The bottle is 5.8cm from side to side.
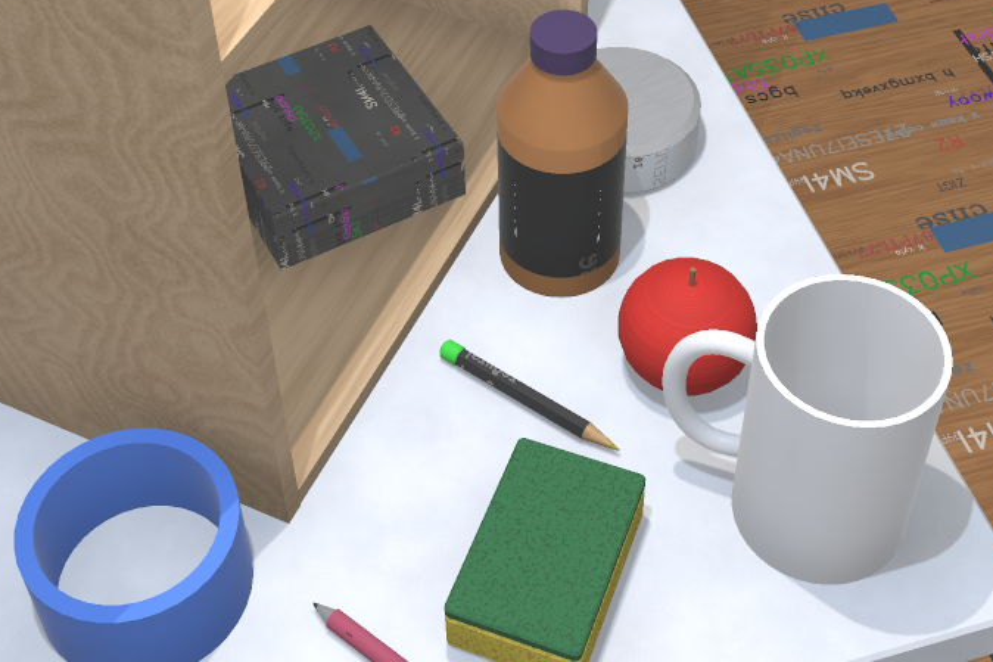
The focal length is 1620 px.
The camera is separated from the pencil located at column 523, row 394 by 74.1cm.
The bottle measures 5.8cm across.
